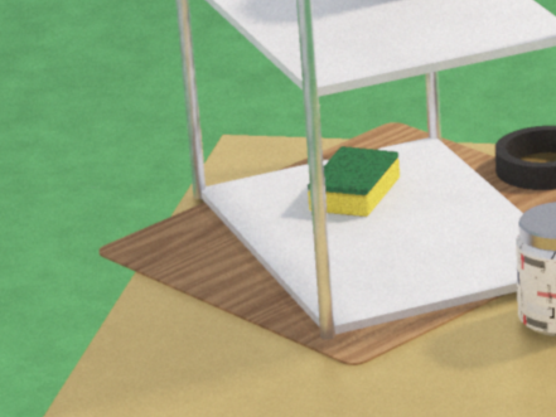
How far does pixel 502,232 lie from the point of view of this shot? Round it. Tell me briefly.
Roughly 283 centimeters.
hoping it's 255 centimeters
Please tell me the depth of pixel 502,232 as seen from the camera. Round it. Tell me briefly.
Close to 283 centimeters.
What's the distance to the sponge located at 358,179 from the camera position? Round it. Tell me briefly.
Depth: 289 centimeters.
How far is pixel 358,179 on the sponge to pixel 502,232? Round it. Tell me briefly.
15 centimeters
